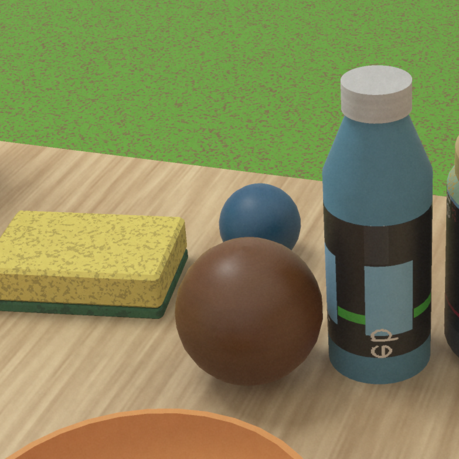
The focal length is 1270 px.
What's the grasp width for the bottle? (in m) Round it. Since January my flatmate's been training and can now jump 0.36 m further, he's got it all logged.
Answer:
I'd put it at 0.05 m.
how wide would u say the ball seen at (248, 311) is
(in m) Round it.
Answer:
Approximately 0.06 m.
